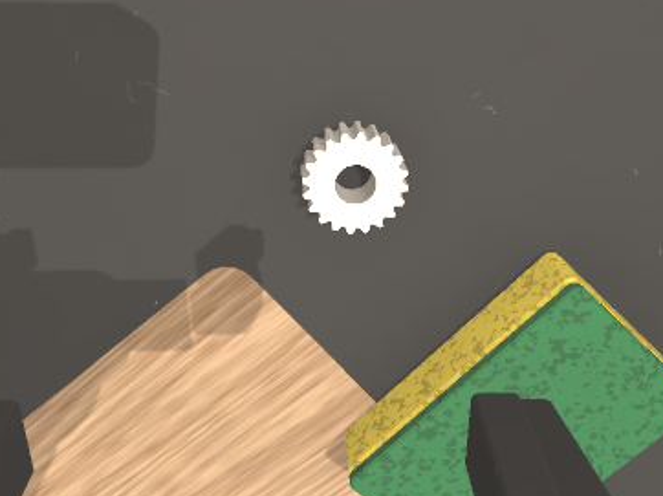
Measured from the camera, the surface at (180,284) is 27.7 centimeters away.
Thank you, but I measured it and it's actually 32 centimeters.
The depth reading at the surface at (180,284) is 32 centimeters.
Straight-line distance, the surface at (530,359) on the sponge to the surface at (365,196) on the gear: 9.4 centimeters.
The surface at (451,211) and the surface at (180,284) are 12.1 centimeters apart.
